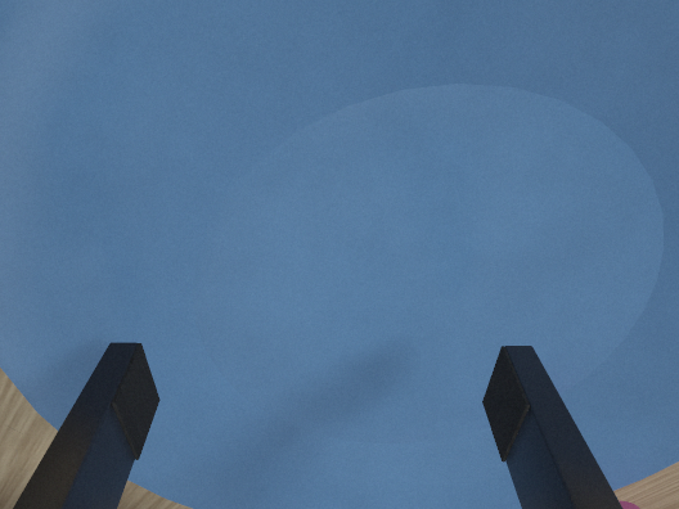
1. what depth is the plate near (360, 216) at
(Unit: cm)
11.4 centimetres
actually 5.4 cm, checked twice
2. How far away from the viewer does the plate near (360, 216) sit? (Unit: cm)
5.4 centimetres
